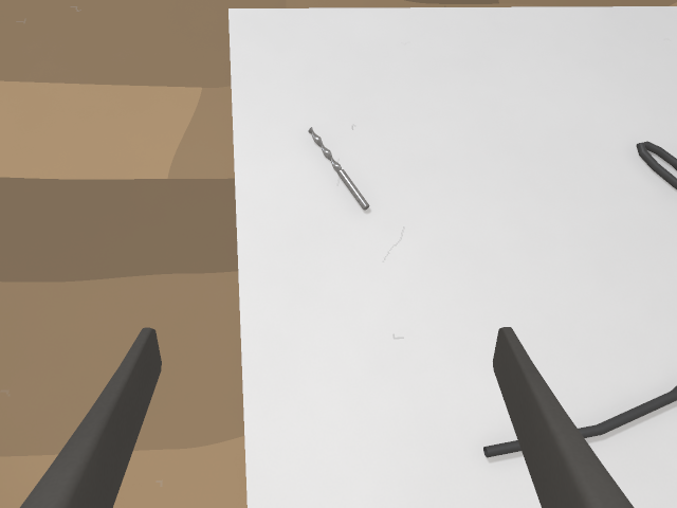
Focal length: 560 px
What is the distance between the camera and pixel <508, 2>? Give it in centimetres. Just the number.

32.2

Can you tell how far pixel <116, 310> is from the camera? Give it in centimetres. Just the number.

22

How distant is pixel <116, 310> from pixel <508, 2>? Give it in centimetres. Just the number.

26.7

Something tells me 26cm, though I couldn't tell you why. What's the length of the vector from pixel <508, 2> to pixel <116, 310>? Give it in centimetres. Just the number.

26.7

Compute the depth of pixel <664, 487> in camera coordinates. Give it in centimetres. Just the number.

20.9

